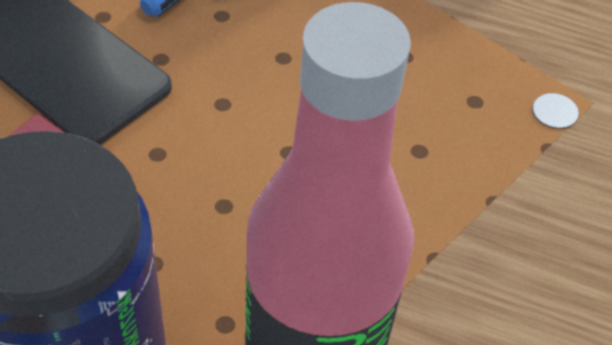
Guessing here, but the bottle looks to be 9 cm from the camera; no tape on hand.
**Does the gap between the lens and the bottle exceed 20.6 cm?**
yep

